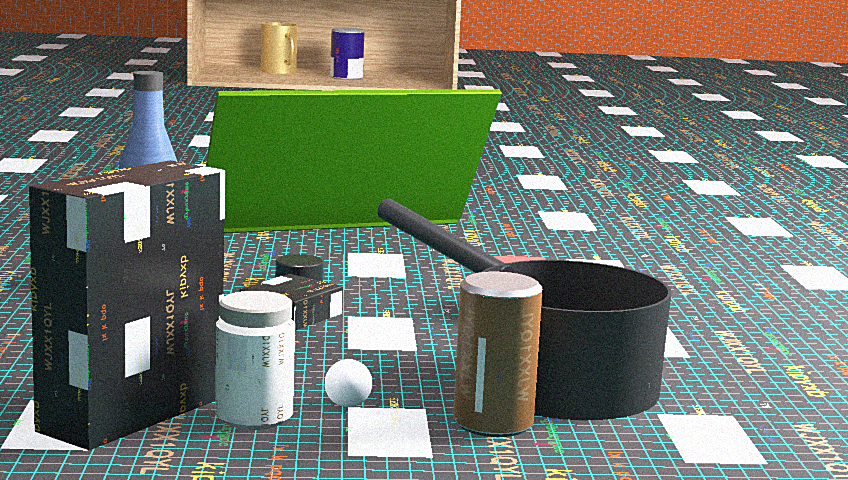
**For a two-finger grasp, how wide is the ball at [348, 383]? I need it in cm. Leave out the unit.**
3.8

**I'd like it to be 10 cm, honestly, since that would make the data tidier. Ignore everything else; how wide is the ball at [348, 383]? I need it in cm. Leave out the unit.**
3.8

